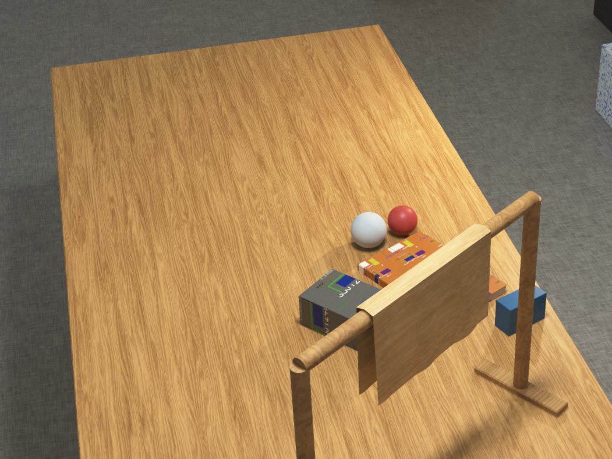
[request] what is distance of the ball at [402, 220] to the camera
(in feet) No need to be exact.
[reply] 7
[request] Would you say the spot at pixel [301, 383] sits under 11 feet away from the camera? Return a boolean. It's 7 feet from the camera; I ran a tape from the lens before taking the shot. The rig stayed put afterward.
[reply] true
